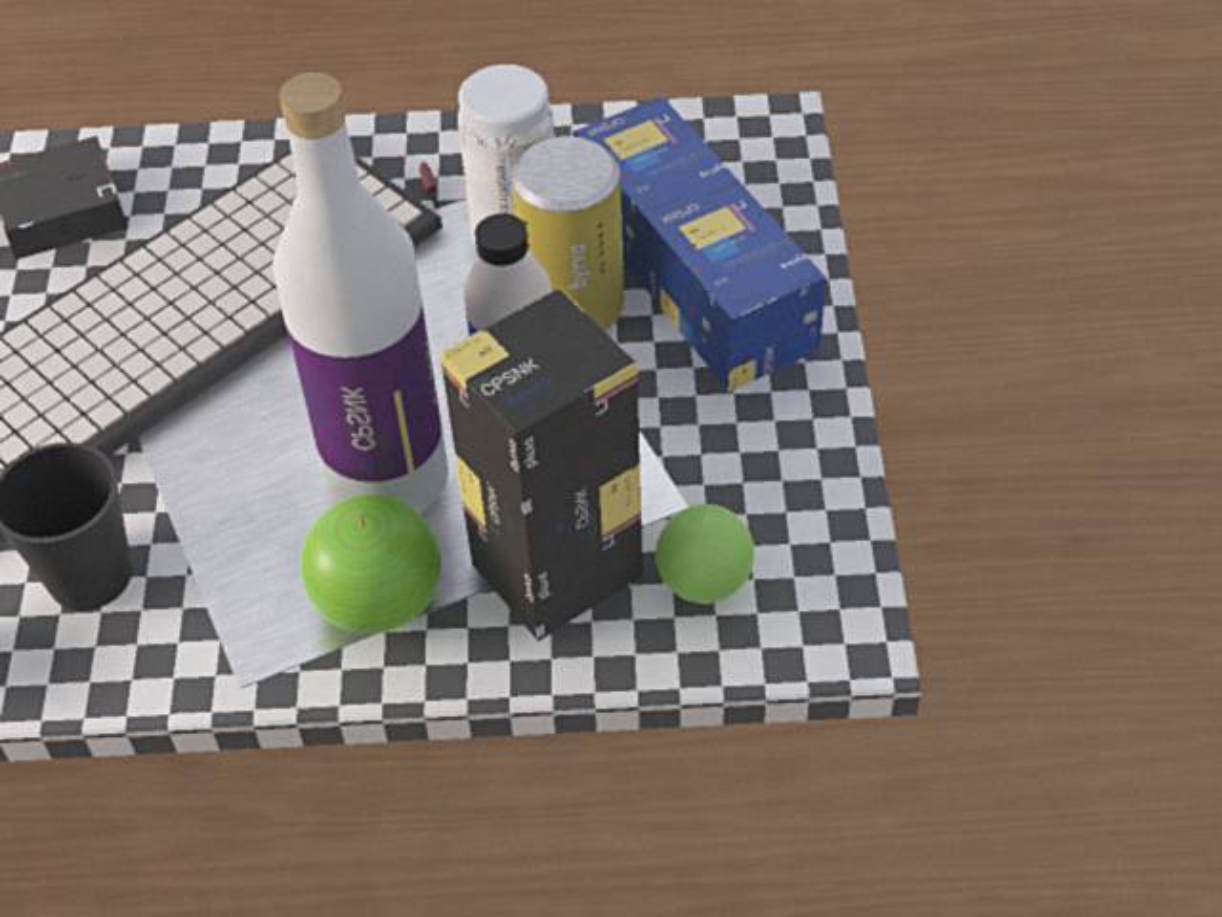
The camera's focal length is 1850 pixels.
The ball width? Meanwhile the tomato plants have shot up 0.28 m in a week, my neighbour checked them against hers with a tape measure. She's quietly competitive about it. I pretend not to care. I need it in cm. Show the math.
Depth ~ 104.2 cm
Opposite edges: (670, 519), (737, 587)
Size in the image = sqrt((737 - 670)**2 + (587 - 519)**2) = 95 px
Real size = depth * size in the image / focal length = 104.2 * 95 / 1850 = 5.4 cm
